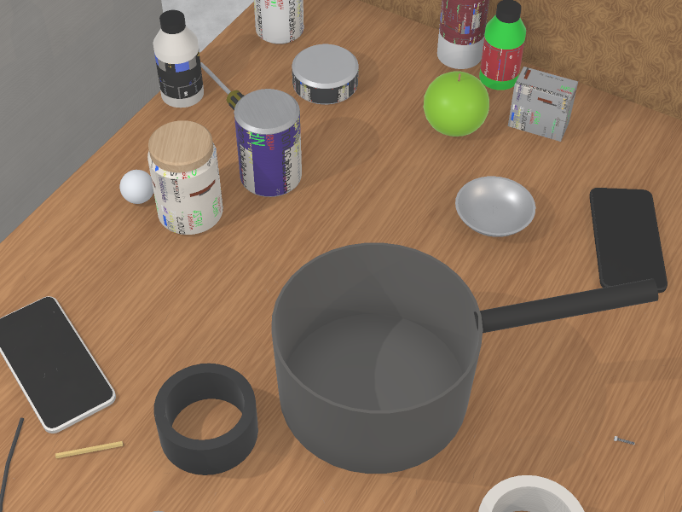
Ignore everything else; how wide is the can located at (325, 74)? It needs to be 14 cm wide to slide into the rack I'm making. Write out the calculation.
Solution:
Distance ≈ 139.5 cm
Endpoints: (292, 74), (357, 74)
Size in the image = 357 − 292 = 65 px
Focal length ≈ 1100 px
True size = distance × size in the image ÷ focal length = 139.5 × 65 ÷ 1100 = 8.2 cm
